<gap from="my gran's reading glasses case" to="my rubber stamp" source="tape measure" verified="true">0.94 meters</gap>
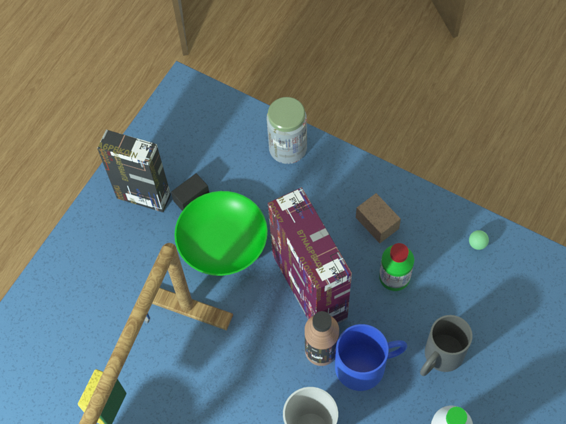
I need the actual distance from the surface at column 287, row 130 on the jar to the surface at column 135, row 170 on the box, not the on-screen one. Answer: 0.27 meters
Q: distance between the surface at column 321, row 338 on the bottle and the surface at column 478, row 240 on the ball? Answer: 0.36 meters
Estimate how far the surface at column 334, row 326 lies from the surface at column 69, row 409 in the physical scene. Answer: 0.47 meters
